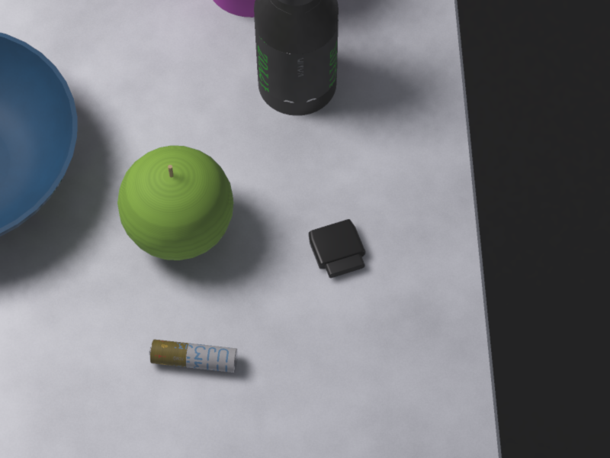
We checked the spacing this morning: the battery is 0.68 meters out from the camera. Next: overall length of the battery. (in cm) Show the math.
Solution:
Depth ≈ 68.0 cm, as given
Endpoints: (149, 350), (236, 360)
Span in pixels = √((236 − 149)² + (360 − 350)²) = 88 px
Focal length ≈ 1540 px
Real span = depth × span in pixels ÷ focal length = 68.0 × 88 ÷ 1540 = 3.9 cm
